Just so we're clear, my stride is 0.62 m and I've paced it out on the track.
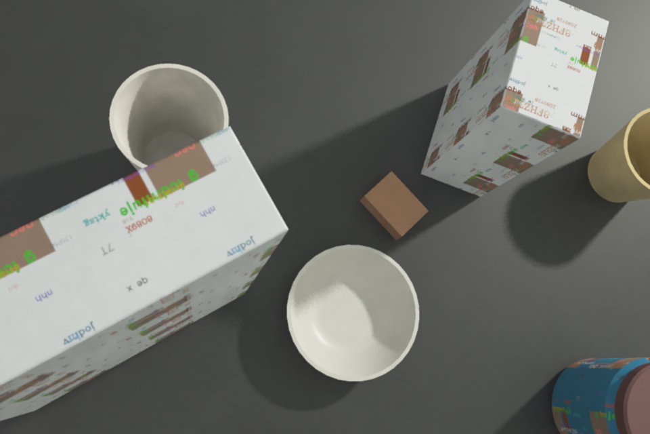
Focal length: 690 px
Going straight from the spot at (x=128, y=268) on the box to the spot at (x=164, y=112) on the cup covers 0.297 m.
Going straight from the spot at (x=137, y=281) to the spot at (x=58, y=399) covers 0.308 m.
